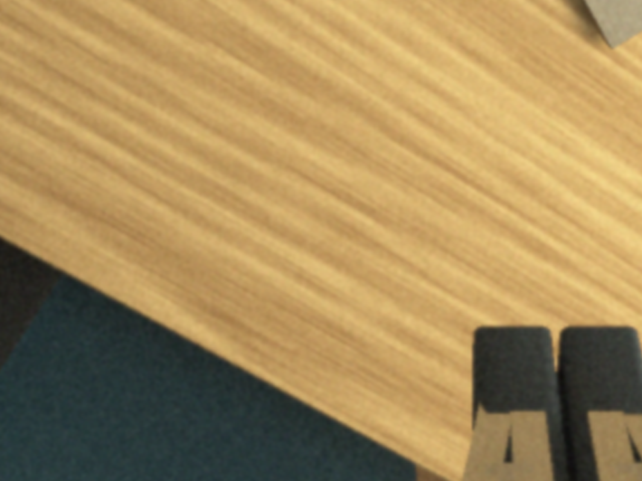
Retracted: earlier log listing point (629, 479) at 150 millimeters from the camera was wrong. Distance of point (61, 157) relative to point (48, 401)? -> 464 millimeters.
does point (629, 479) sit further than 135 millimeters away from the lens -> No.
